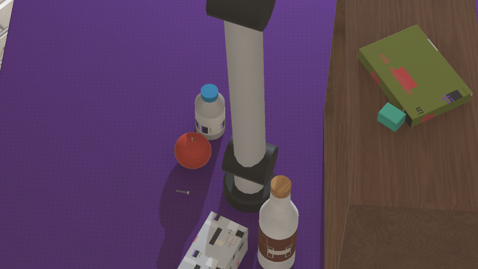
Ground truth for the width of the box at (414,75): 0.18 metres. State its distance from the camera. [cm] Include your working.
Actual span ~ 18.0 cm (as stated)
Opposite edges: (386, 37), (443, 113)
Span in pixels = sqrt((443 - 386)**2 + (113 - 37)**2) = 95 px
Focal length ~ 1100 px
Distance from the camera = focal length * actual span / span in pixels = 1100 * 18.0 / 95 = 208.4 cm
